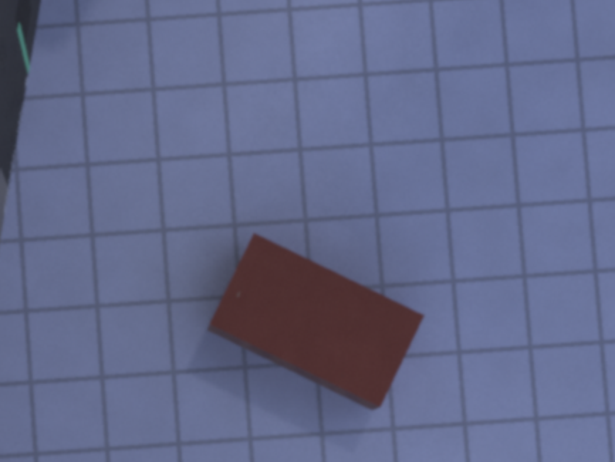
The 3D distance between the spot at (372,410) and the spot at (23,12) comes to 0.118 meters.
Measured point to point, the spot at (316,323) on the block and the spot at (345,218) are 0.032 meters apart.
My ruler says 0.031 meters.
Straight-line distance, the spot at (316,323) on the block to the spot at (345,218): 0.031 meters.
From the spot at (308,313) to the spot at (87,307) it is 0.049 meters.
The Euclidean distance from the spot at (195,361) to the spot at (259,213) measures 0.034 meters.
